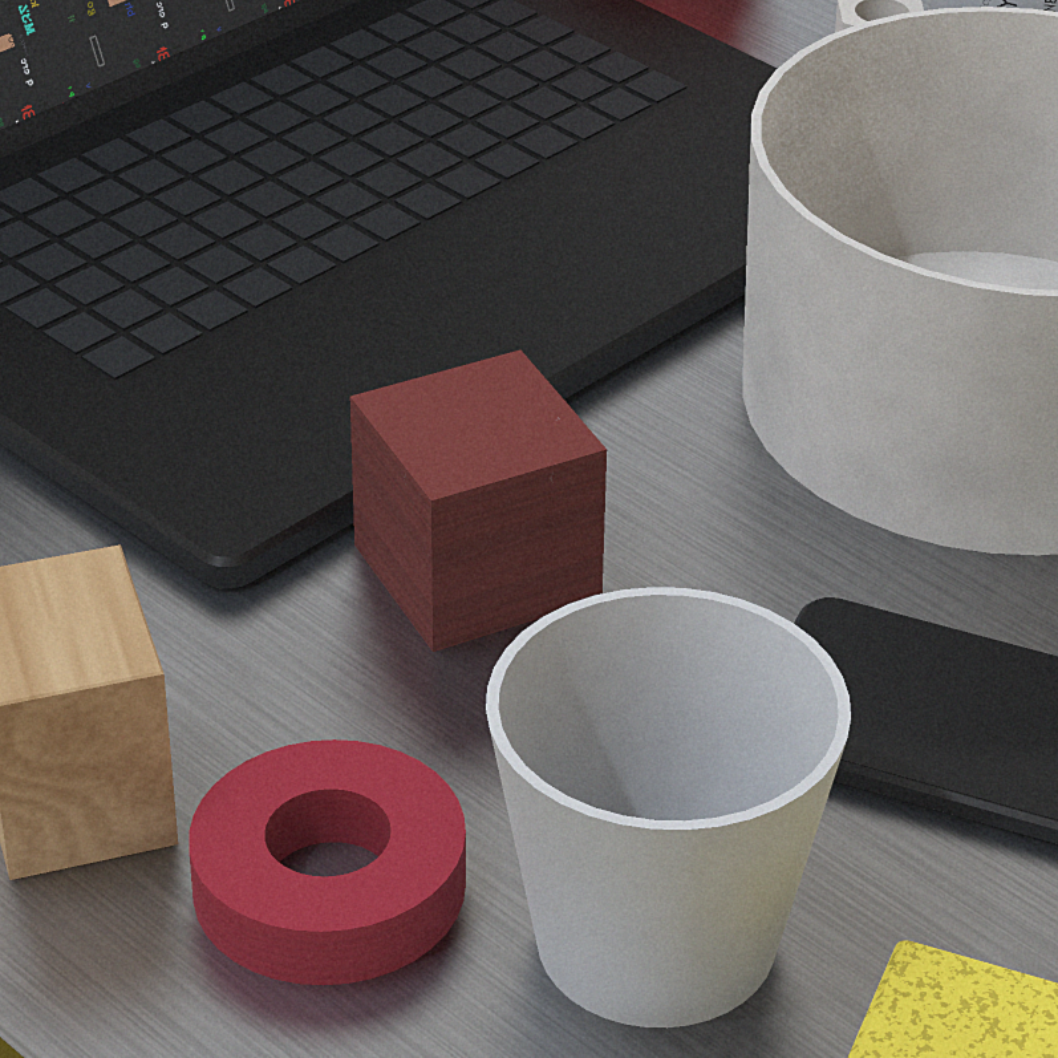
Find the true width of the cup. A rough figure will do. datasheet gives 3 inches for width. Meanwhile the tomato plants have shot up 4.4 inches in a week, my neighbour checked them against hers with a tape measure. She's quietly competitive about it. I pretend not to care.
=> 3 inches.
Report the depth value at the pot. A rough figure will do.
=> 38 inches.
